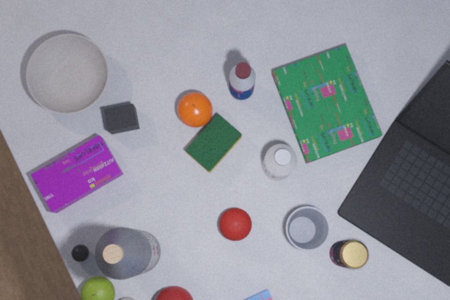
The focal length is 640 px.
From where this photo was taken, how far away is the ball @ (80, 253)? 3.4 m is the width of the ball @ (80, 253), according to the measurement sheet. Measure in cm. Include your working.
3.4 m can't be right, so I'll go by the picture.
Actual size ~ 3.4 cm
Opposite edges: (71, 253), (88, 253)
Apparent size = 88 - 71 = 17 px
Distance from the camera = focal length * actual size / apparent size = 640 * 3.4 / 17 = 128.0 cm
